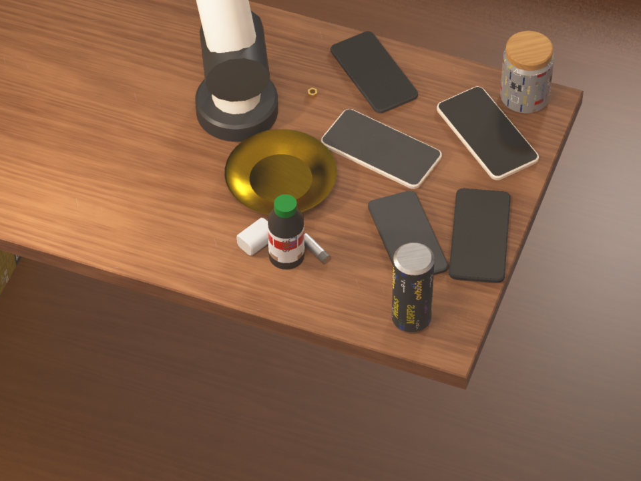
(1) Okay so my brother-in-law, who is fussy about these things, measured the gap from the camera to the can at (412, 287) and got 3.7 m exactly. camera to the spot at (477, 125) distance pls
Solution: It's 4.05 m away.
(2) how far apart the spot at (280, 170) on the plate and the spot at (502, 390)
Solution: I get 0.99 m.
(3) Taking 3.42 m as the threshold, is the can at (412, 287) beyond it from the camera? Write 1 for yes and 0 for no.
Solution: 1
